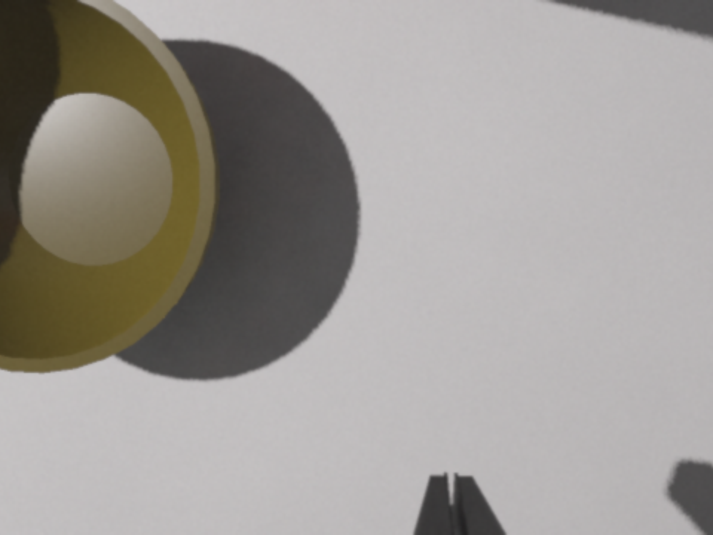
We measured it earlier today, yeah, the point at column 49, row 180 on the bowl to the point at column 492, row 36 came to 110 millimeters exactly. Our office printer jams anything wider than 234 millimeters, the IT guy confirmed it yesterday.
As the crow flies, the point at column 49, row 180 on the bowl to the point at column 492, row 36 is 110 millimeters.
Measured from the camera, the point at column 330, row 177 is 173 millimeters away.
